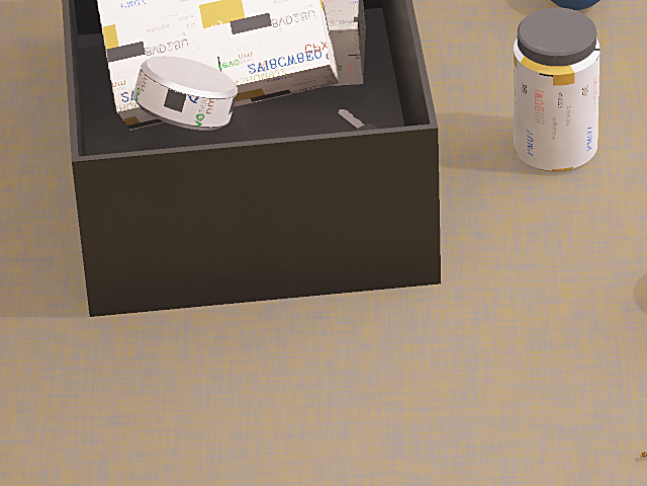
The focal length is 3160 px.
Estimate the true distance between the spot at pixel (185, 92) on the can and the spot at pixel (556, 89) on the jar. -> 1.1 feet
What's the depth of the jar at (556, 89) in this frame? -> 9 feet
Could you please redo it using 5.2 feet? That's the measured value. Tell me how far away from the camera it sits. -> 5.2 feet
